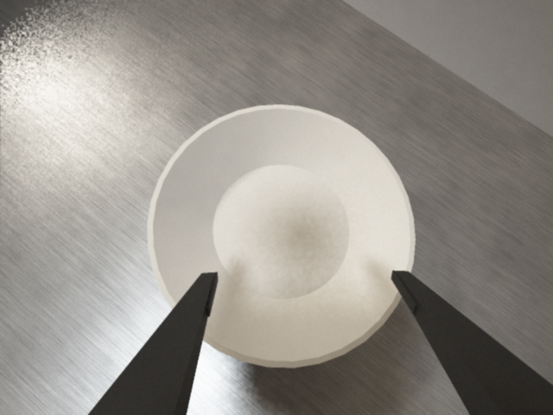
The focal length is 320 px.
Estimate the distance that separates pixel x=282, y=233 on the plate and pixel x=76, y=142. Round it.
My estimate is 15 cm.

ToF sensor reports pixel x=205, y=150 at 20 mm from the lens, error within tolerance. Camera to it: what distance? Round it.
I think there's been a mix-up: it looks like 20 cm, not 20 mm.

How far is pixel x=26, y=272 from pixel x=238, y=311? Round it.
Somewhere around 12 cm.

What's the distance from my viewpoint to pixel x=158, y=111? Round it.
22 cm.

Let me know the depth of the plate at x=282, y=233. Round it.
It's roughly 20 cm from the lens.

